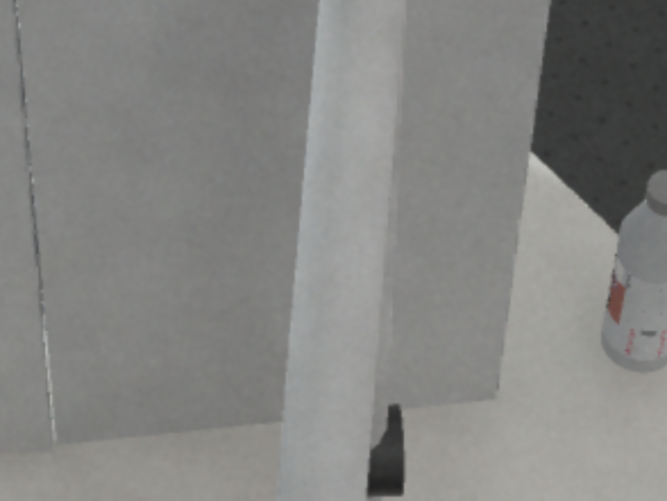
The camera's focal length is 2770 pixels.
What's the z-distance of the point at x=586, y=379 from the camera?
2 m.
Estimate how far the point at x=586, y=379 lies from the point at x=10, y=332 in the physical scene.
0.4 m.
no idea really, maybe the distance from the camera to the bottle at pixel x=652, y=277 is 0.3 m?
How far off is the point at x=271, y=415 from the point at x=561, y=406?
0.2 m.
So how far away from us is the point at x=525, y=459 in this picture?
1.9 m.
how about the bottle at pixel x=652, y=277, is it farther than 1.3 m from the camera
Yes.
